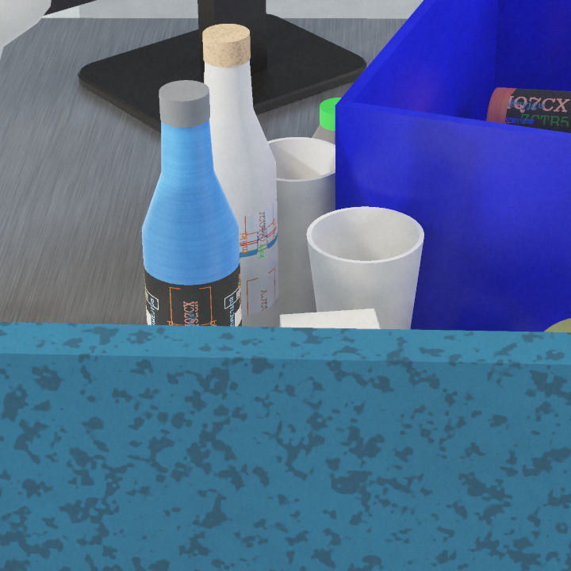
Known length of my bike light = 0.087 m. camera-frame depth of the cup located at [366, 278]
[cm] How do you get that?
True size ~ 7.0 cm
Edges: (309, 257), (417, 273)
Apparent size = sqrt((417 - 309)**2 + (273 - 257)**2) = 109 px
Focal length ~ 1920 px
Depth = focal length * true size / apparent size = 1920 * 7.0 / 109 = 123.3 cm
